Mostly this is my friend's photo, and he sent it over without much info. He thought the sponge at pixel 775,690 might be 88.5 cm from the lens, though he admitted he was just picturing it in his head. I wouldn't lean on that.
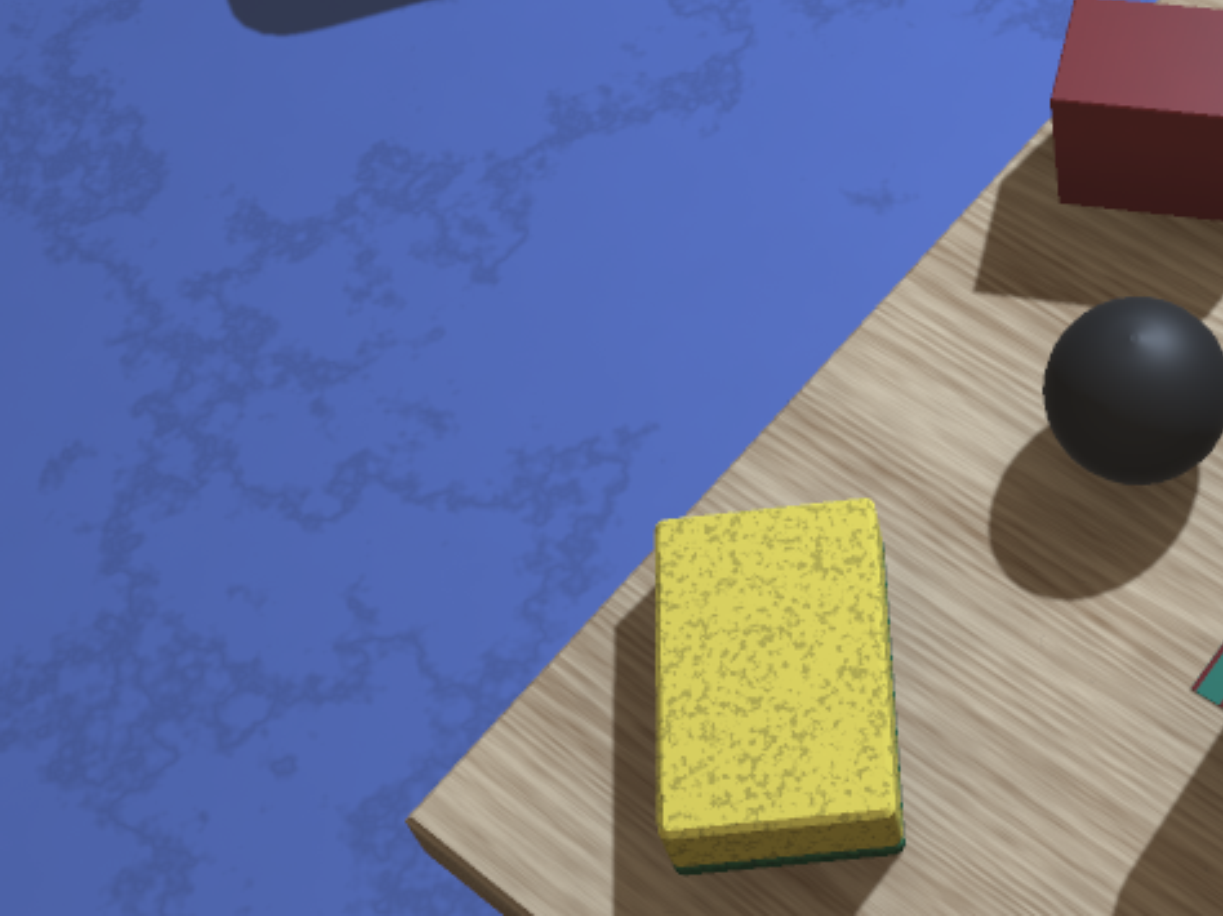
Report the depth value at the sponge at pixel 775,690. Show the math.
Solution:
Actual size ~ 11.2 cm
Endpoints: (759, 508), (784, 866)
Size in pixels = sqrt((784 - 759)**2 + (866 - 508)**2) = 359 px
Focal length ~ 2520 px
Distance from the camera = focal length * actual size / size in pixels = 2520 * 11.2 / 359 = 78.6 cm
